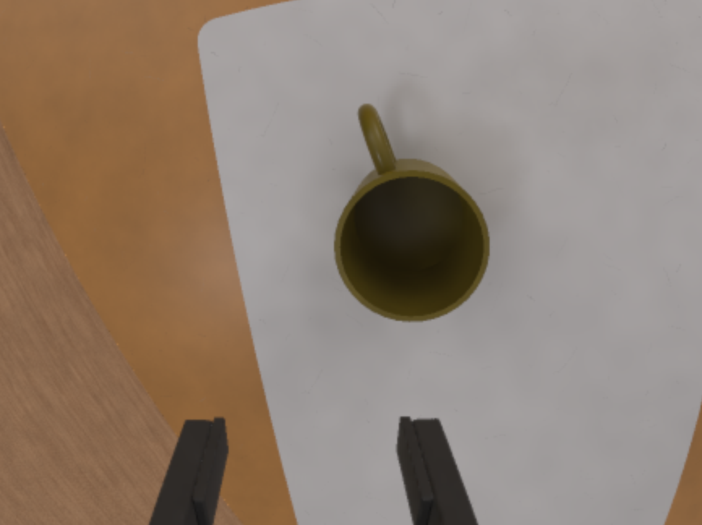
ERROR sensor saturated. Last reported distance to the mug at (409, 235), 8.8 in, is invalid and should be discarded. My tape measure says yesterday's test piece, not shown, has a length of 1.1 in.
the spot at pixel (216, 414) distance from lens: 14.5 in
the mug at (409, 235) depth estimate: 12.2 in
